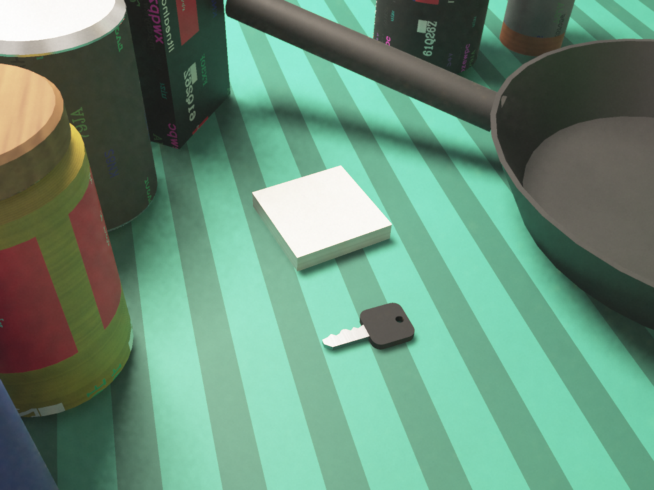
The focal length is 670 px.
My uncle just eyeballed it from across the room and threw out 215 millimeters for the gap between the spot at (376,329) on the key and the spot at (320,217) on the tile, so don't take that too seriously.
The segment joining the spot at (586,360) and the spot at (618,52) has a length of 226 millimeters.
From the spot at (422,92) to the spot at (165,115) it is 149 millimeters.
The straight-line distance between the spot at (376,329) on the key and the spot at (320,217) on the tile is 74 millimeters.
